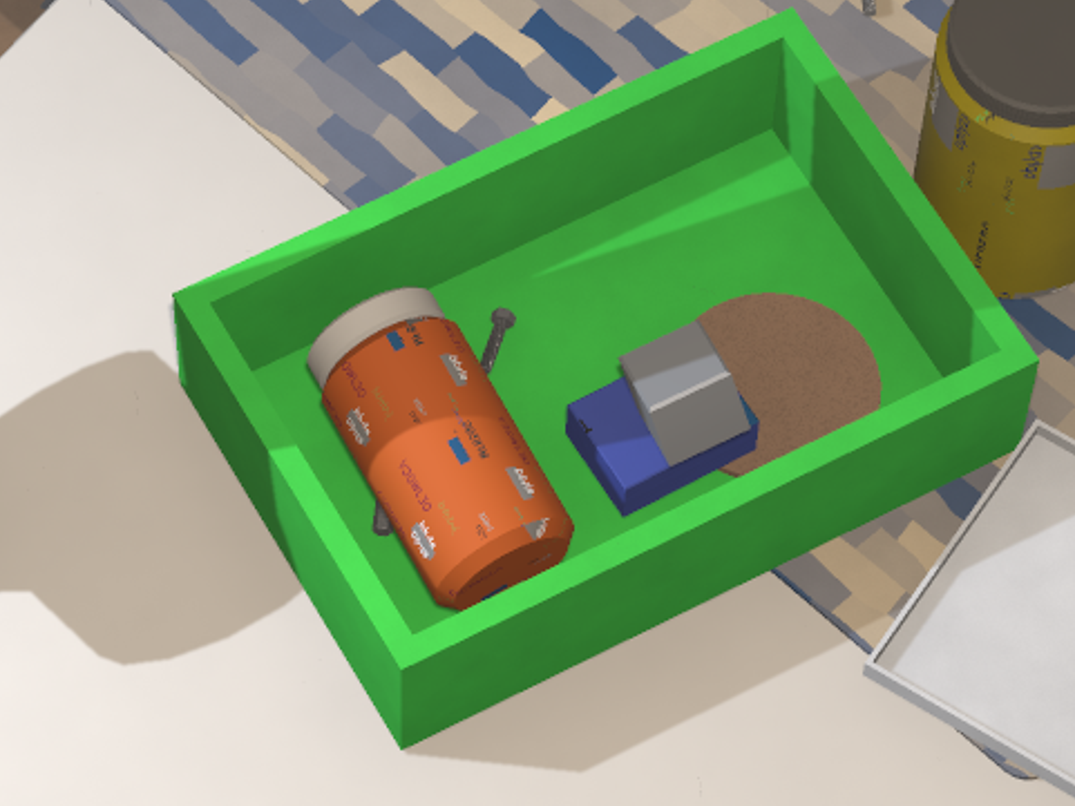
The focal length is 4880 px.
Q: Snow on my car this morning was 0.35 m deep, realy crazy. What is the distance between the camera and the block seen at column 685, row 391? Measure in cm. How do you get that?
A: Real span ≈ 4.0 cm
Opposite edges: (640, 413), (728, 371)
Span in the image = √((728 - 640)² + (413 - 371)²) = 98 px
Depth = focal length × real span / span in the image = 4880 × 4.0 / 98 = 199.2 cm
